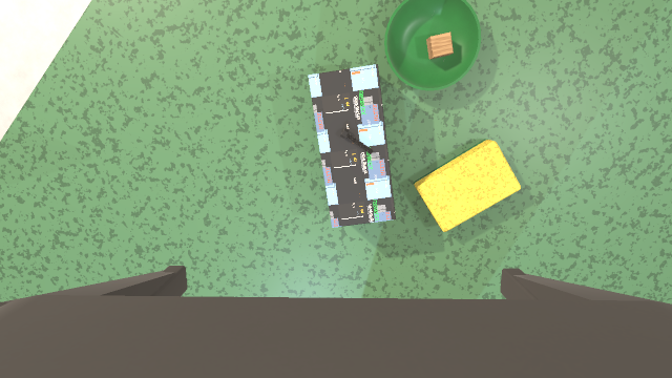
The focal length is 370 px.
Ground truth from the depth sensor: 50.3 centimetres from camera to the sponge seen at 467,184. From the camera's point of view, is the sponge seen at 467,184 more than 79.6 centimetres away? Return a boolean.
false
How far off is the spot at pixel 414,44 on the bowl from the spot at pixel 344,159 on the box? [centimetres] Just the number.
18.5
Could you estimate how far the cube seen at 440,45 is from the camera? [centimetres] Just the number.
46.7
